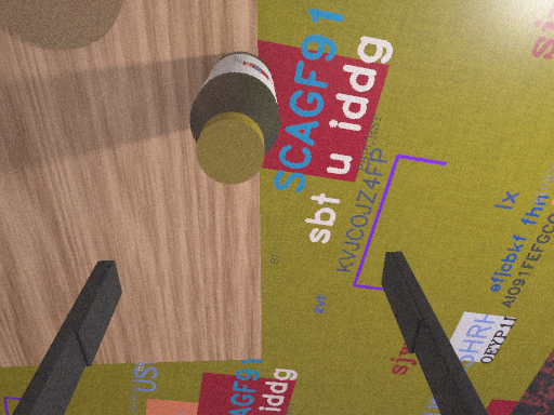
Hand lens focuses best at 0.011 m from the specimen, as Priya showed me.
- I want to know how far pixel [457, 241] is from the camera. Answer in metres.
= 0.394
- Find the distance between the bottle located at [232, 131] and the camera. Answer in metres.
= 0.176
